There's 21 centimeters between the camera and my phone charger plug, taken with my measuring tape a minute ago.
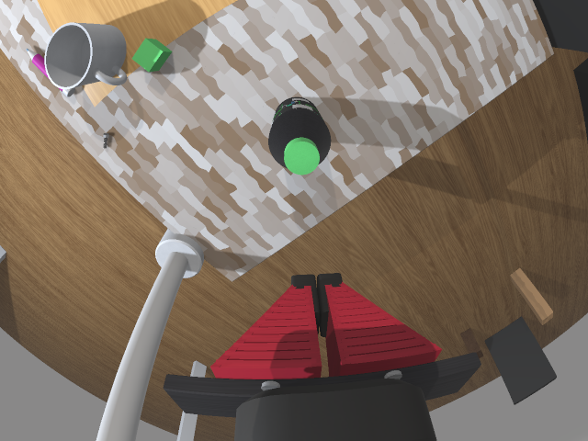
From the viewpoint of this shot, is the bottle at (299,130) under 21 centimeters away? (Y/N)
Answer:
N.
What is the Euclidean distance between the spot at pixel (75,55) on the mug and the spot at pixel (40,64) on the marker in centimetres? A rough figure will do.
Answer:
8
